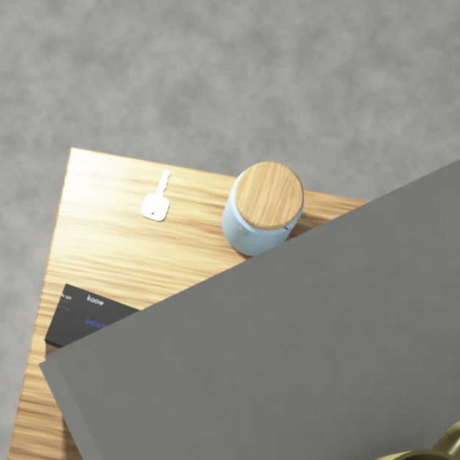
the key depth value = 1331 mm.
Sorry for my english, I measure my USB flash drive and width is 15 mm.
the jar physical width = 73 mm.
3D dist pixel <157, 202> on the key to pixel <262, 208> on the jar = 168 mm.
